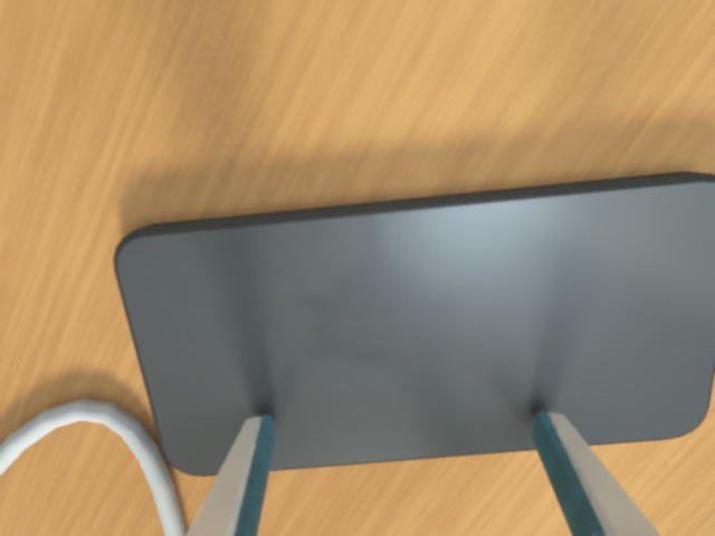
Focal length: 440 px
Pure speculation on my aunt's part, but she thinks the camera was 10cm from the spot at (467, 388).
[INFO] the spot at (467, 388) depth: 11.4cm
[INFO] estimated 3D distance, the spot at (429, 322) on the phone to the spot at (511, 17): 7.2cm
